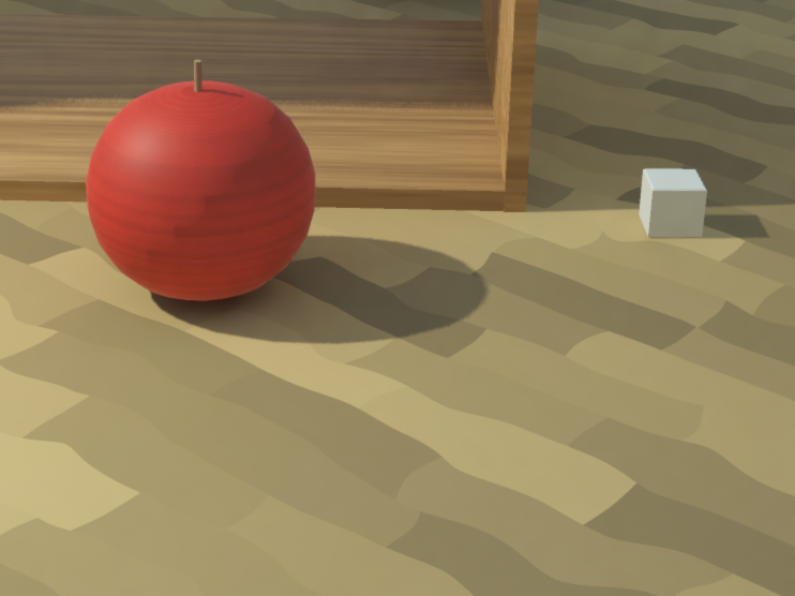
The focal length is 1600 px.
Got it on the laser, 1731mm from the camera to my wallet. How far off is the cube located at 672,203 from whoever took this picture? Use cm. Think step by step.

True span ≈ 2.3 cm
Endpoints: (640, 203), (705, 203)
Apparent span = 705 - 640 = 65 px
Depth = focal length * true span / apparent span = 1600 * 2.3 / 65 = 56.6 cm
